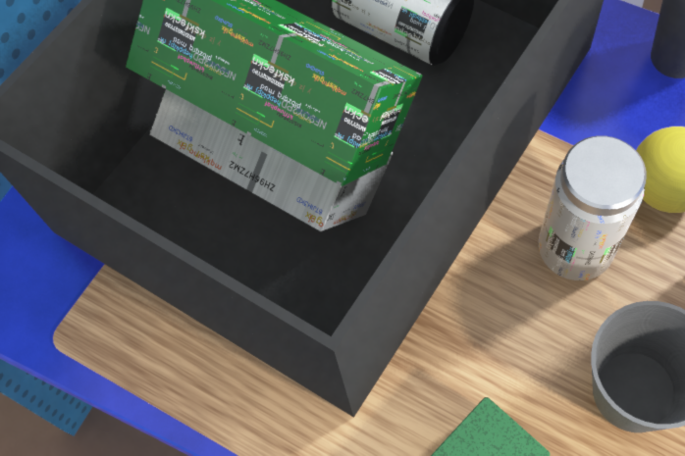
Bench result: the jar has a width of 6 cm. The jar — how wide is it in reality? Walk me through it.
Actual span = 6.0 cm, as given
No estimate is needed, so the answer is 6.0 cm.
